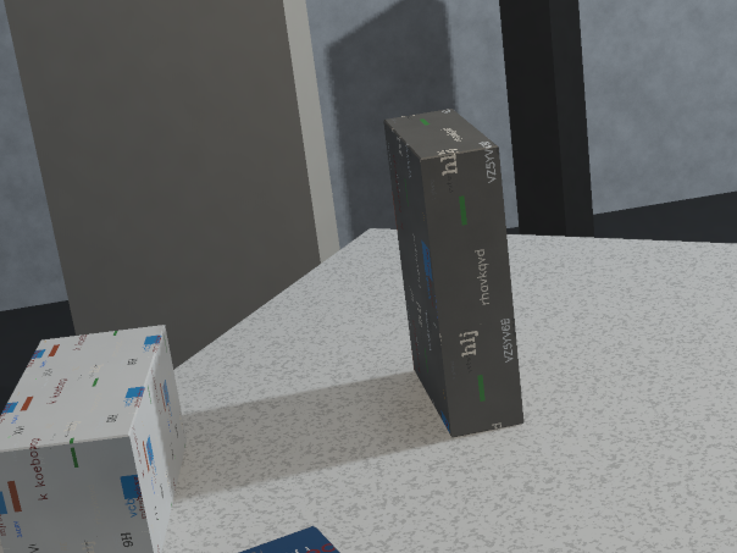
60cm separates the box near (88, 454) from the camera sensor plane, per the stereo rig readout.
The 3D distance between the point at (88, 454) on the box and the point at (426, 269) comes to 20.4cm.
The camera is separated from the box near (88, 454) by 60cm.
